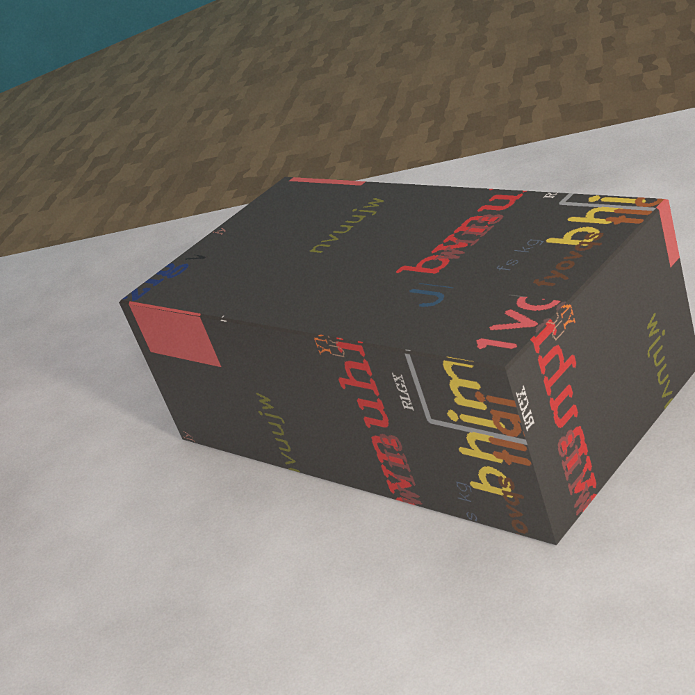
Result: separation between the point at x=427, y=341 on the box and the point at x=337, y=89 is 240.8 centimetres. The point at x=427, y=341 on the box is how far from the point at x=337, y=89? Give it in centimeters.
240.8
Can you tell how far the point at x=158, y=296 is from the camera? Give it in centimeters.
43.1
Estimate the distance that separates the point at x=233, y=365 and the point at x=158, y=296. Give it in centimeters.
4.1
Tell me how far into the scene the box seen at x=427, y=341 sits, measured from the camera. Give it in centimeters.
35
